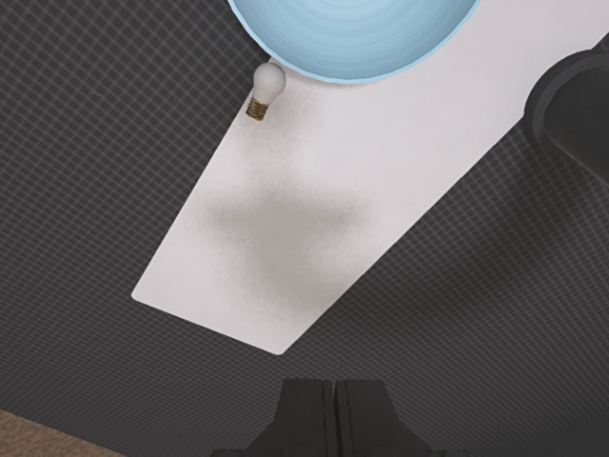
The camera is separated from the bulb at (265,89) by 32.4 cm.
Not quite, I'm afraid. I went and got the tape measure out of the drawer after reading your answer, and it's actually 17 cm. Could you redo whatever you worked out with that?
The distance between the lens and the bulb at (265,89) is 17 cm.
